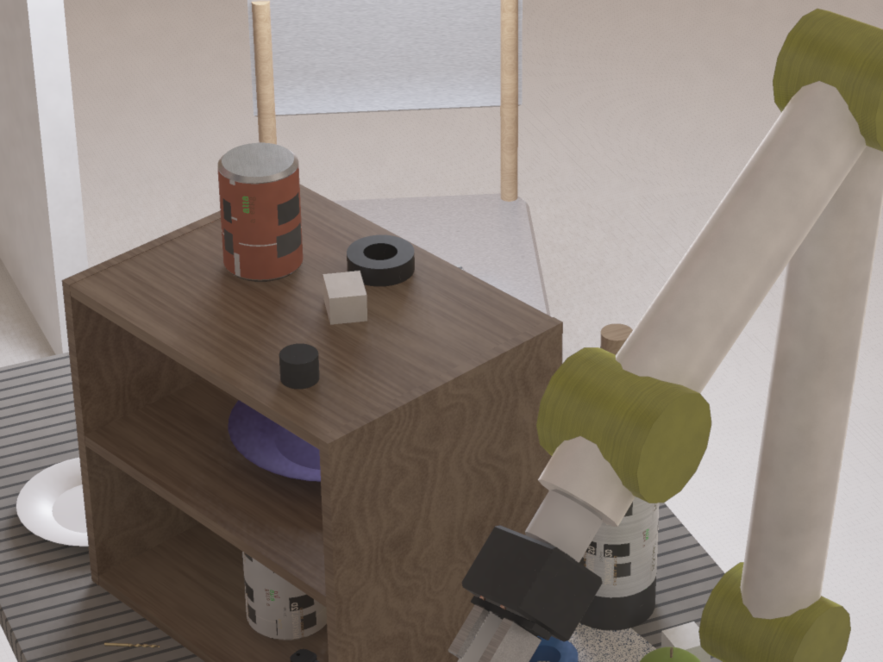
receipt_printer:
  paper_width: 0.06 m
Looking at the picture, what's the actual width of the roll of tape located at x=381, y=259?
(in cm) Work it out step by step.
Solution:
Depth ≈ 249.2 cm
Opposite edges: (347, 260), (414, 260)
Apparent span = 414 - 347 = 67 px
Focal length ≈ 2710 px
Real span = depth * apparent span / focal length = 249.2 * 67 / 2710 = 6.2 cm
